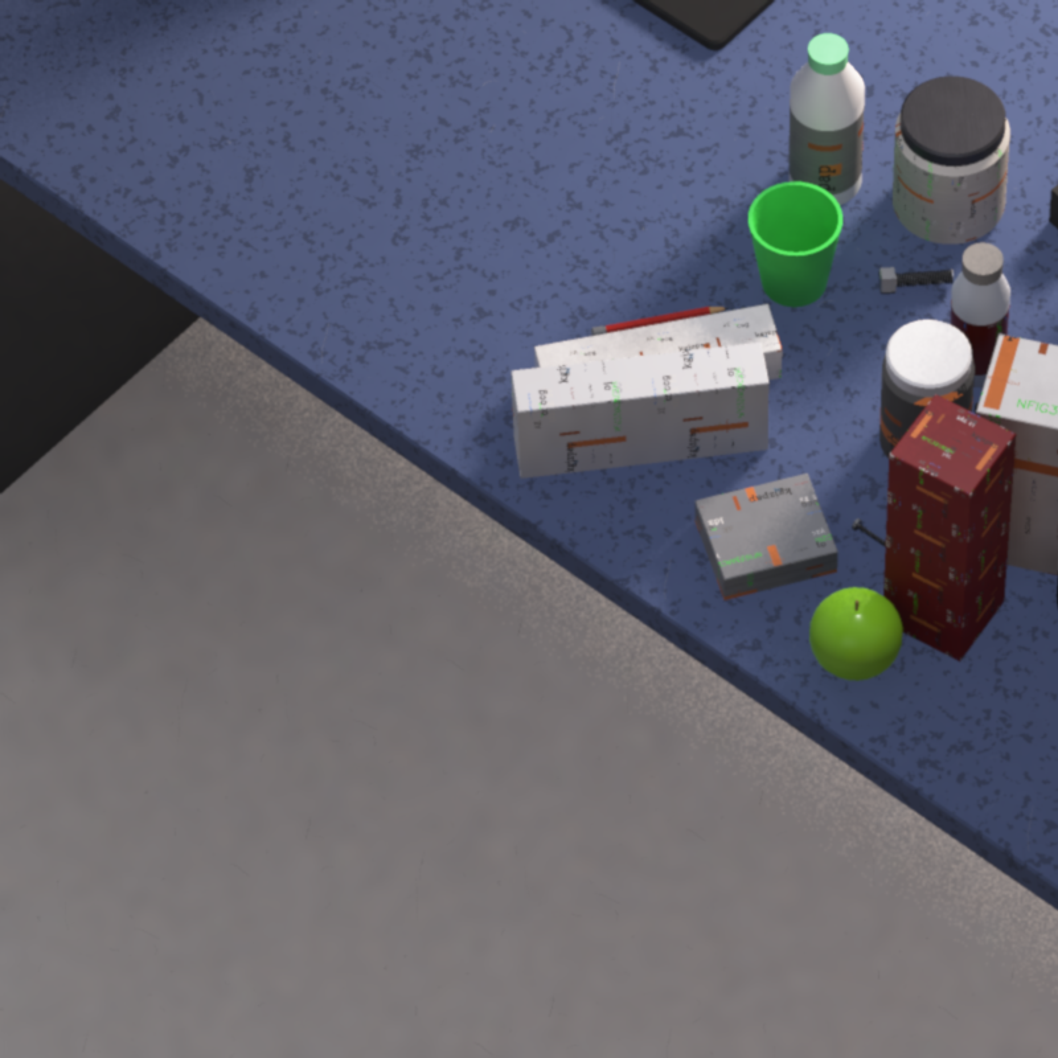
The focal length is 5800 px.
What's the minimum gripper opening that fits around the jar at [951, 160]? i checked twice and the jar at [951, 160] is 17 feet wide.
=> About 0.3 feet, going by the photo. Is 17 feet a typo?
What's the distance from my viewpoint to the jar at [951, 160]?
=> 14.3 feet.
